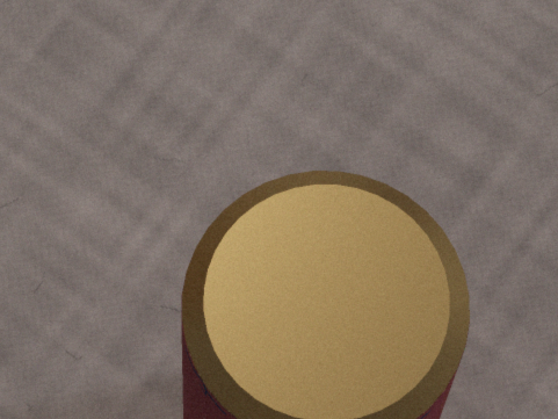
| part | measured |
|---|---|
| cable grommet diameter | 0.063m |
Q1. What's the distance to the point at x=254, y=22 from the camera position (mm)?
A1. 669 mm

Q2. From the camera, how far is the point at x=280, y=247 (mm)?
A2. 512 mm

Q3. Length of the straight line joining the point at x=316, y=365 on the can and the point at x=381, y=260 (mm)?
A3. 23 mm

